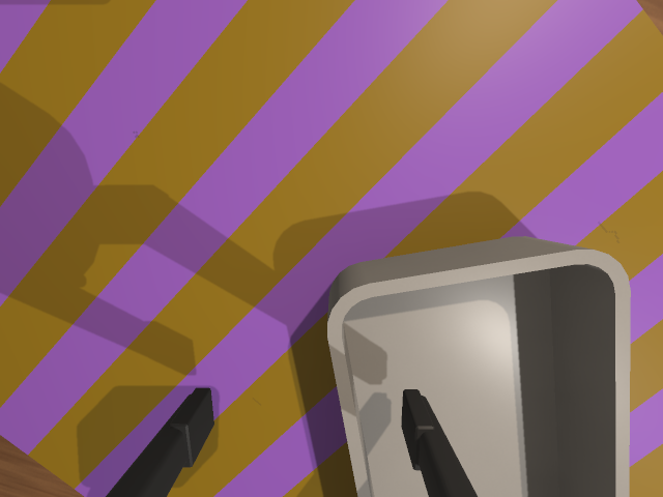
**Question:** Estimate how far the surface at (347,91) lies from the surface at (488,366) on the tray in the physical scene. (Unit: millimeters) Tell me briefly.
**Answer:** Looks like 112 millimetres.

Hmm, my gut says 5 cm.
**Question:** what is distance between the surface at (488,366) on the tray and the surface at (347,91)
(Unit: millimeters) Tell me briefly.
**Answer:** Around 112 millimetres.

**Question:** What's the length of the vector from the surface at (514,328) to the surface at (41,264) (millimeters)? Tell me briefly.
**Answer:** approx 179 millimetres

